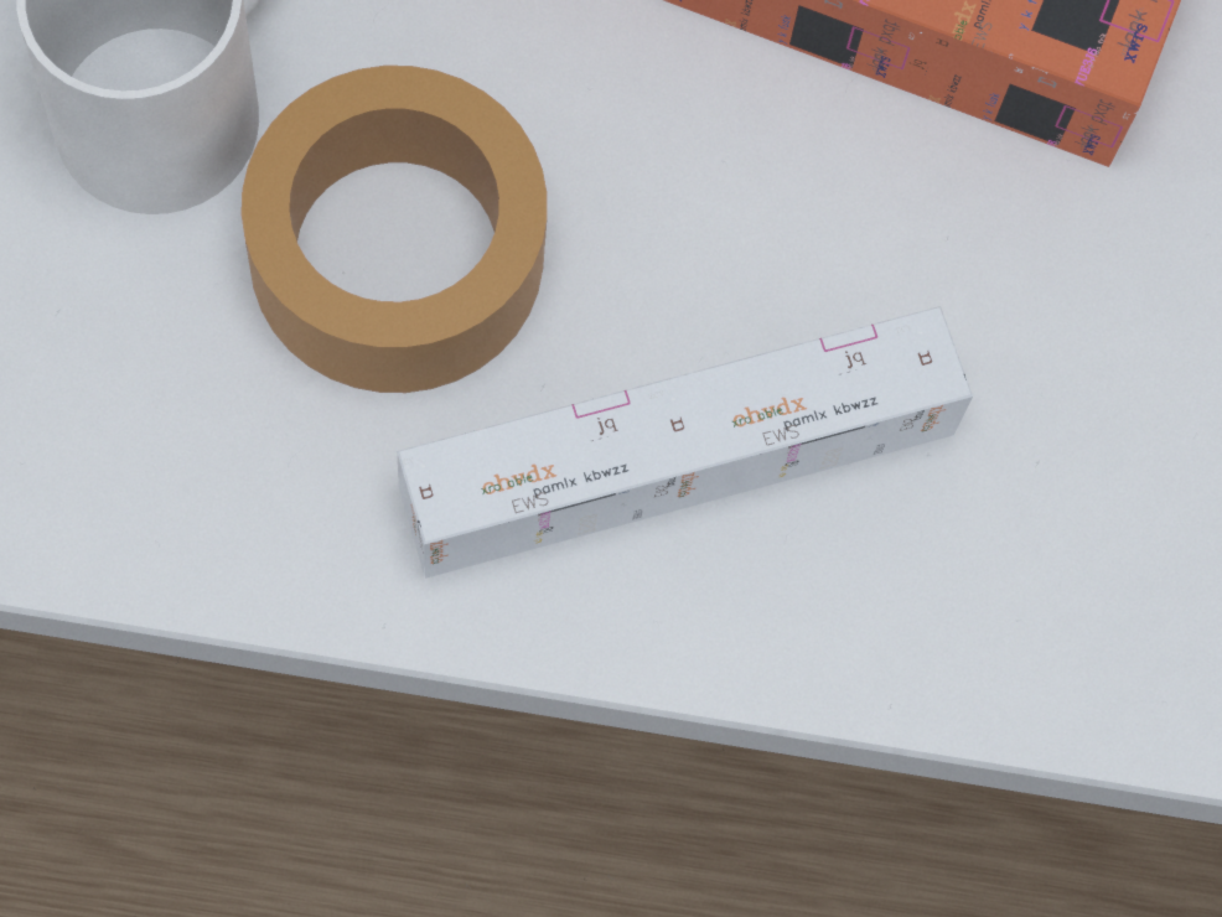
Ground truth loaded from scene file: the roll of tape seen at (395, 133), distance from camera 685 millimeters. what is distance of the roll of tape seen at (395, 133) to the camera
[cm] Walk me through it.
Depth = 68.5 cm (as stated)
No estimate is needed, so the answer is 68.5 cm.
